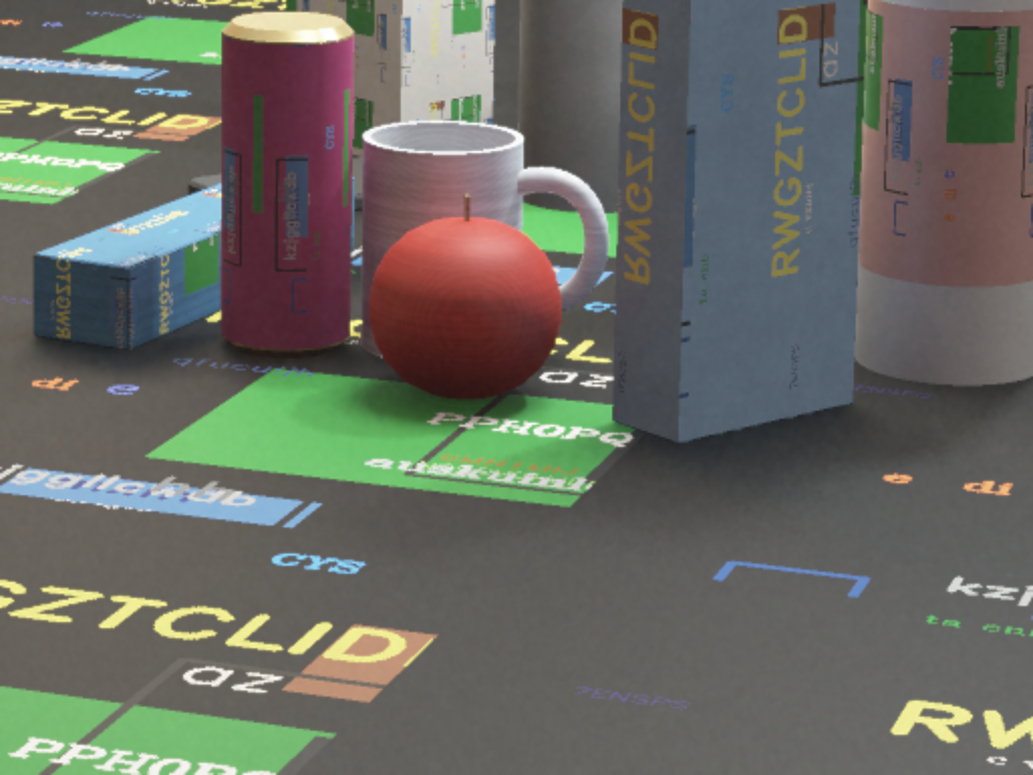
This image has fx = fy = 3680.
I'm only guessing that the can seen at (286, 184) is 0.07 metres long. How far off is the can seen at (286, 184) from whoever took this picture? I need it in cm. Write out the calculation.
True size ≈ 13.8 cm
Edges: (285, 357), (288, 13)
Size in pixels = √((288 − 285)² + (357 − 13)²) = 344 px
Depth = focal length × true size ÷ size in pixels = 3680 × 13.8 ÷ 344 = 147.6 cm
